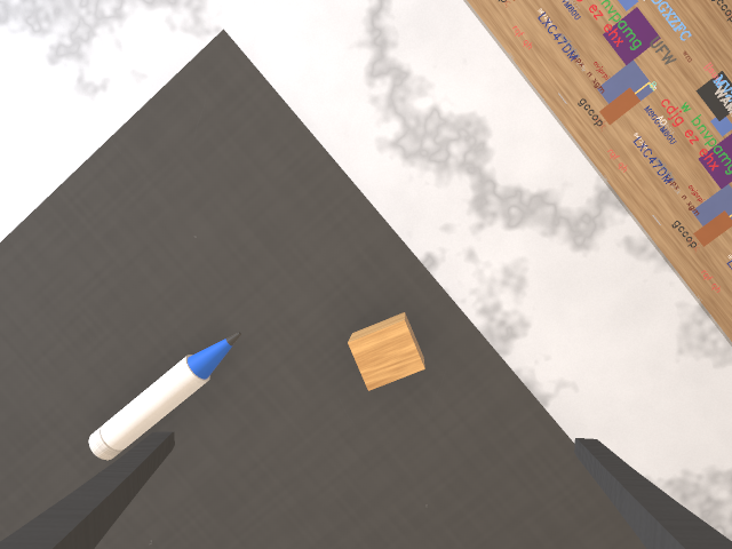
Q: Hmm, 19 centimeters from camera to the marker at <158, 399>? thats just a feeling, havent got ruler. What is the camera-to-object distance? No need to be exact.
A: Approx. 28 centimeters.
